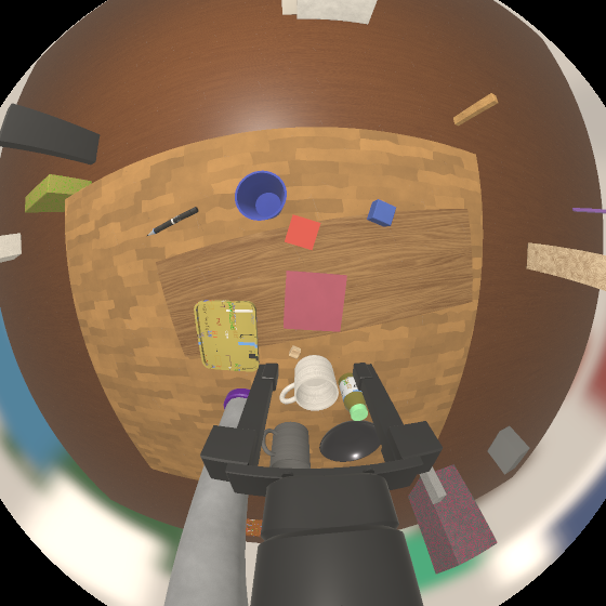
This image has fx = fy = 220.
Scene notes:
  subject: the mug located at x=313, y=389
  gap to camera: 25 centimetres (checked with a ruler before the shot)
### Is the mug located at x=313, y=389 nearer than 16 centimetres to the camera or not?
No

